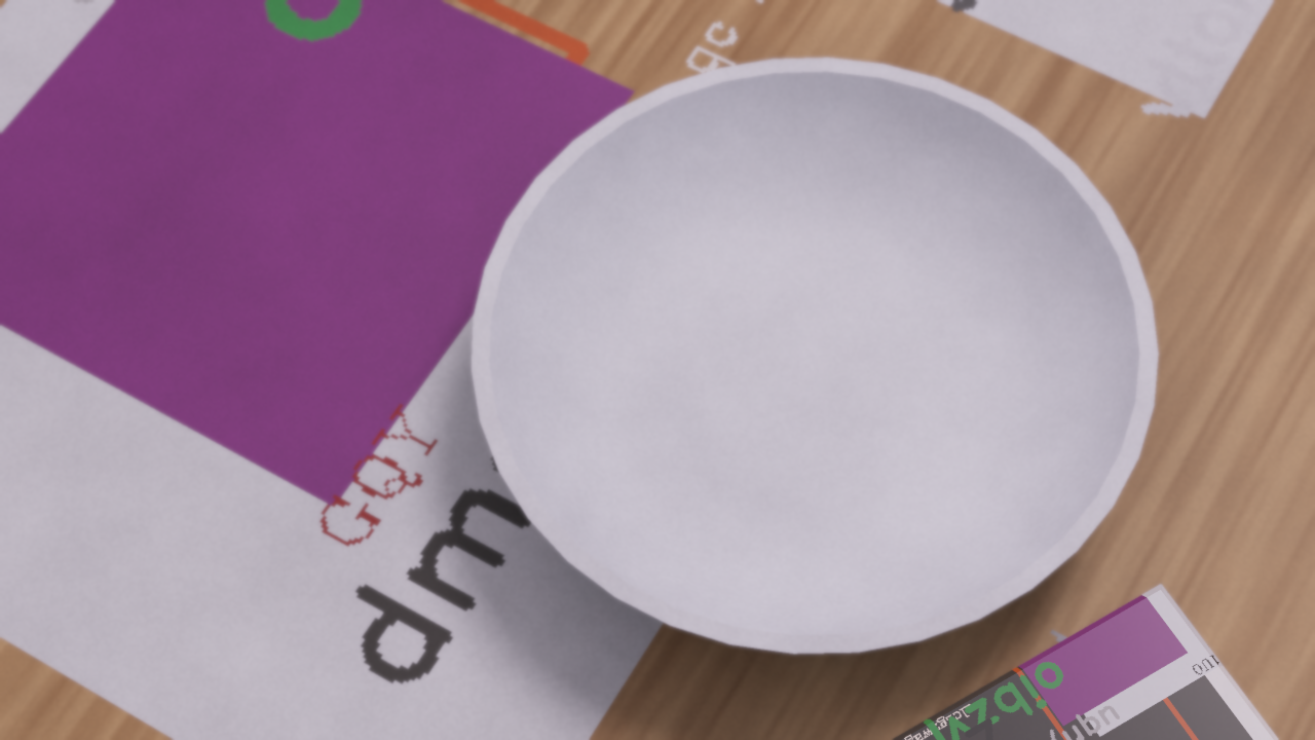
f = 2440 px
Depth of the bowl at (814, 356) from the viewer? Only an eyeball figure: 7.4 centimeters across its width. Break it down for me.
Real size ≈ 11.2 cm
Edges: (472, 355), (1157, 355)
Size in the image = 1157 - 472 = 685 px
Depth = focal length × real size / size in the image = 2440 × 11.2 / 685 = 39.9 cm
